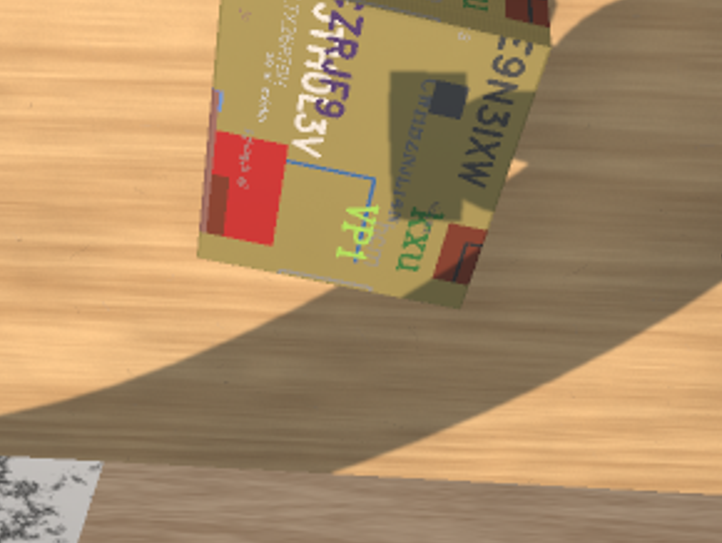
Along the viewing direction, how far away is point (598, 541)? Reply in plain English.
The camera sees point (598, 541) at a depth of 78.1 cm.
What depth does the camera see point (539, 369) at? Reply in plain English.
The distance between the lens and point (539, 369) is 37 cm.
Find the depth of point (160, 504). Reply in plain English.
Seen from the camera, point (160, 504) lies at a depth of 81.6 cm.
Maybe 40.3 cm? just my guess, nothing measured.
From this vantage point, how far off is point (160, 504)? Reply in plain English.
Point (160, 504) has a depth from the camera of 81.6 cm.
